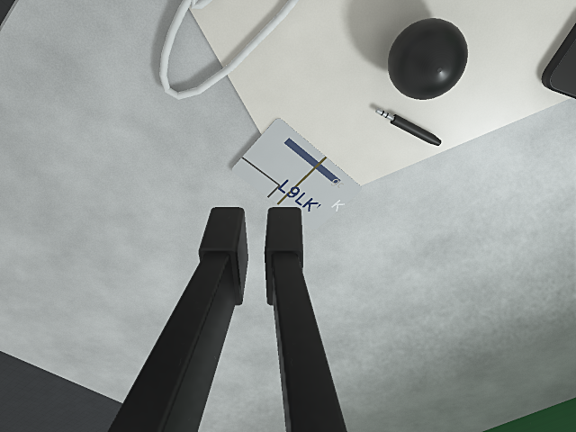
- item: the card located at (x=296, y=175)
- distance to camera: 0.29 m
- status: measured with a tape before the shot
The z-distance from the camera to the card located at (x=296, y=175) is 0.29 m.
